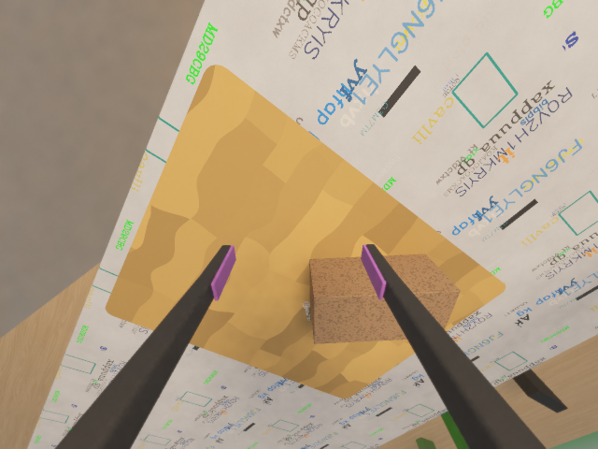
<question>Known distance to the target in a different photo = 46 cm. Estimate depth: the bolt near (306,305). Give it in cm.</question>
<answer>28 cm.</answer>
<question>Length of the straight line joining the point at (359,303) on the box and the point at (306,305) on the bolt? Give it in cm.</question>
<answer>9 cm.</answer>
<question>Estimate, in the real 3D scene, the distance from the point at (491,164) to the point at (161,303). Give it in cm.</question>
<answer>41 cm.</answer>
